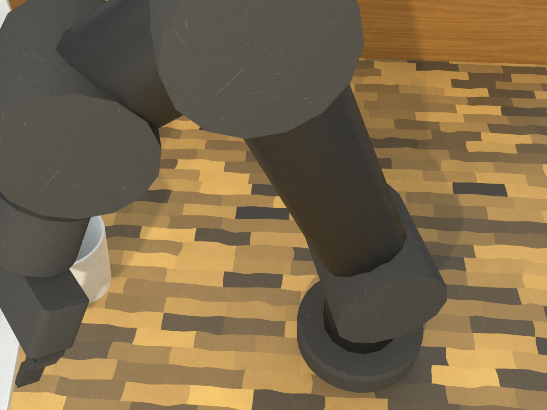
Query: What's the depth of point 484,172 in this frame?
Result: 0.839 metres
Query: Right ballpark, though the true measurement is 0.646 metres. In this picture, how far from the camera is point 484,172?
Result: 0.646 metres
